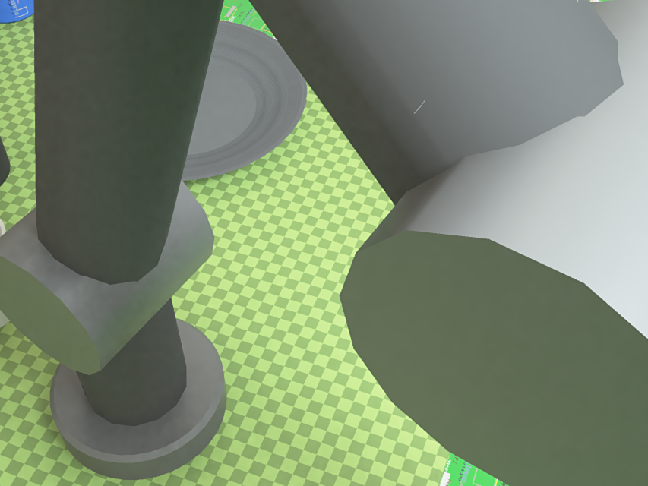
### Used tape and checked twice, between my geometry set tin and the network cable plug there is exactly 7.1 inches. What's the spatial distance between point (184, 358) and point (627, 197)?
20.3 inches

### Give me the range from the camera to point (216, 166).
33.7 inches

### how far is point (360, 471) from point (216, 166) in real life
12.9 inches

